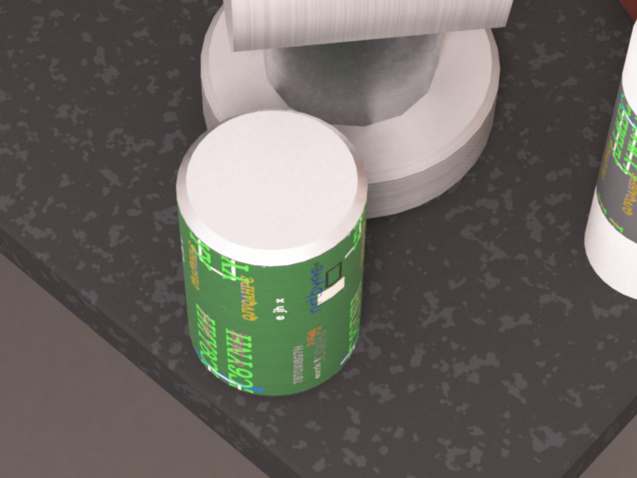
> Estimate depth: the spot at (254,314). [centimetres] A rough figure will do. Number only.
72
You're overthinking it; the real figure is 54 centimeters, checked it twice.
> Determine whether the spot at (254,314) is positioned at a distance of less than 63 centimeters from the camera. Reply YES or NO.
YES.
